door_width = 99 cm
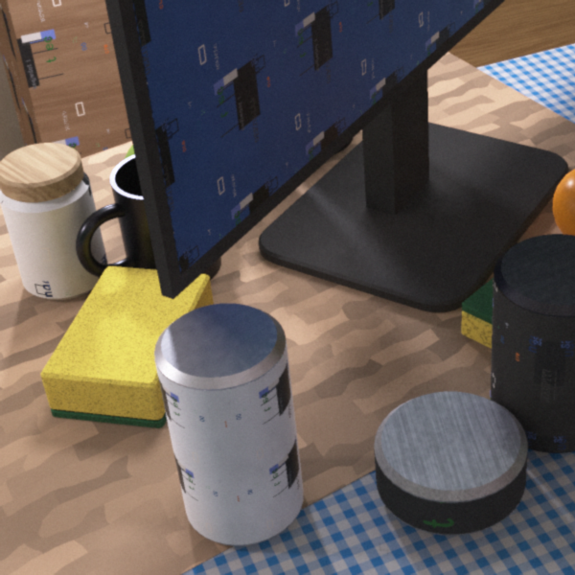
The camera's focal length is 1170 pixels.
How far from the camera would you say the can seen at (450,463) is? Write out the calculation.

Actual span ≈ 8.2 cm
Edges: (375, 463), (526, 463)
Span in the image = 526 − 375 = 151 px
Depth = focal length × actual span ÷ span in the image = 1170 × 8.2 ÷ 151 = 63.5 cm
